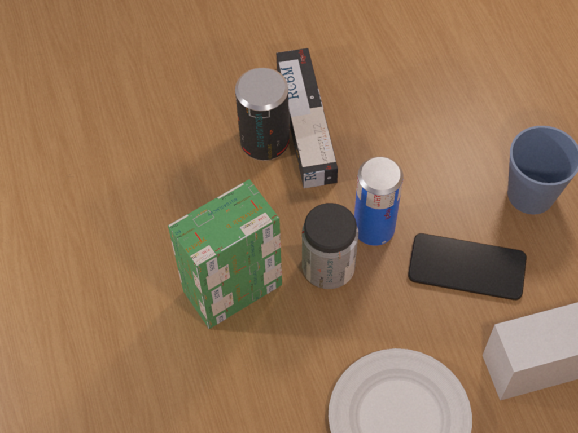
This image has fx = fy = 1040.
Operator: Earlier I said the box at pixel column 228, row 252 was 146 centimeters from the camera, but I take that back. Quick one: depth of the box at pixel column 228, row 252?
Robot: 112.7 centimeters
